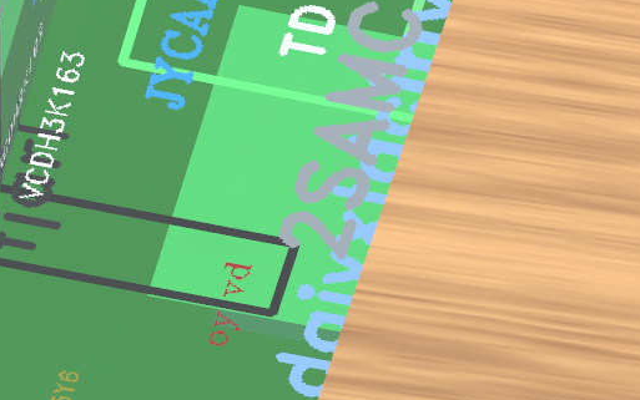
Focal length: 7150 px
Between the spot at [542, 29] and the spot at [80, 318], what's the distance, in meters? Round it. 0.3
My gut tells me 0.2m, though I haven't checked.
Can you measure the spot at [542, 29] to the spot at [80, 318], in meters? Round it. 0.3
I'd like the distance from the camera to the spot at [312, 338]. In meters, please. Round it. 1.3
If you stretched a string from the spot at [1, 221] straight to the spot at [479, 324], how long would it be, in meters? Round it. 0.2
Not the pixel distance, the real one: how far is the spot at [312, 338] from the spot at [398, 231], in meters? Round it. 0.2
